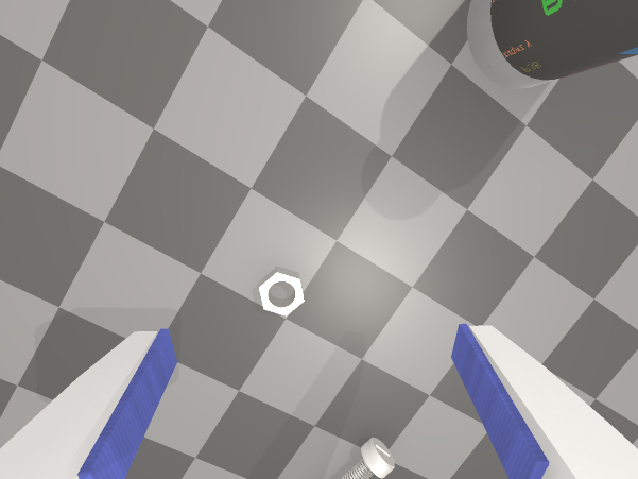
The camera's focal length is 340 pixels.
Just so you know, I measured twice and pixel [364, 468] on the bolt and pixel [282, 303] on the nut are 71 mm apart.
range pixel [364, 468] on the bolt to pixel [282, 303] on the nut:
71 mm.
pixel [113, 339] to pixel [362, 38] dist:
123 mm.
